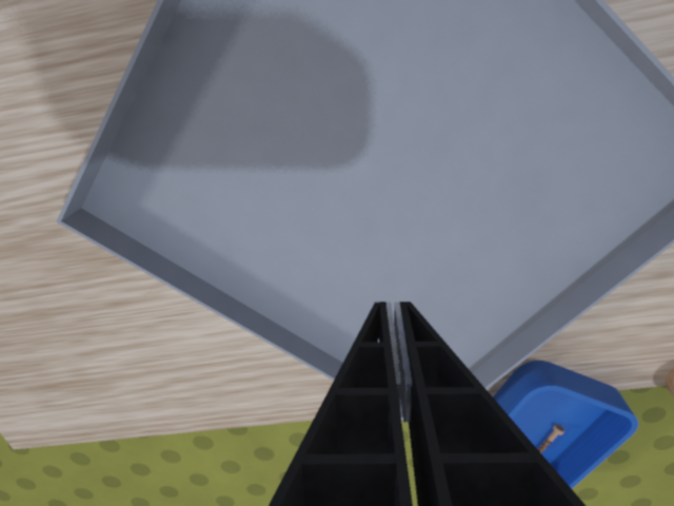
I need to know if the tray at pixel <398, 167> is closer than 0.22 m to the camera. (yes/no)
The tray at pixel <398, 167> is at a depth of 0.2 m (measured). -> Yes
